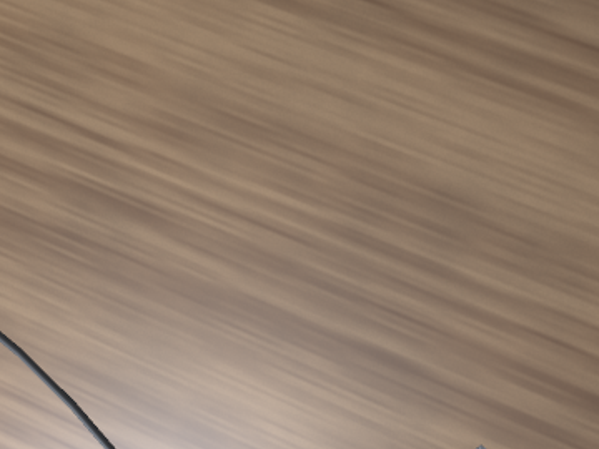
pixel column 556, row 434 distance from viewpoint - 31 cm
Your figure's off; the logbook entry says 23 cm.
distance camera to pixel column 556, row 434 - 23 cm
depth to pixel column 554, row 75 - 22 cm
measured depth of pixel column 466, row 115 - 23 cm
